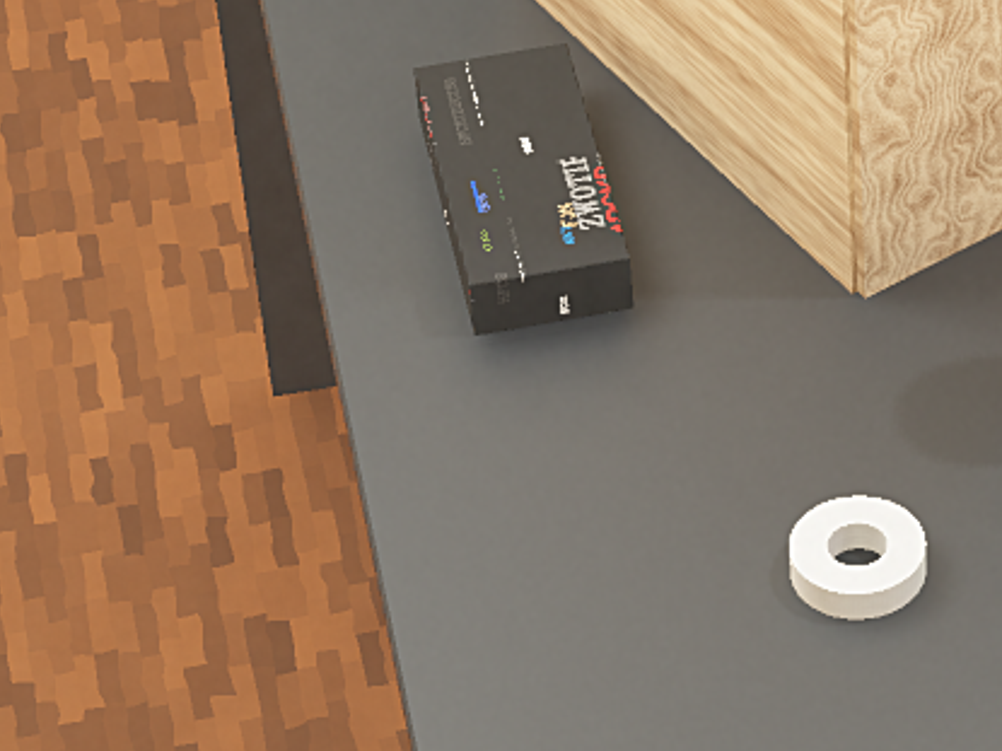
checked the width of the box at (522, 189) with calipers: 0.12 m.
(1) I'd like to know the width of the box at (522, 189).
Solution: 0.12 m
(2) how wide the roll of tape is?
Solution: ~0.09 m
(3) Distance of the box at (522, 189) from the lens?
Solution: ~3.57 m
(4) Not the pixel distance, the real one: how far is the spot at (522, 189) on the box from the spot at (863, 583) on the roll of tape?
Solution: ~0.45 m
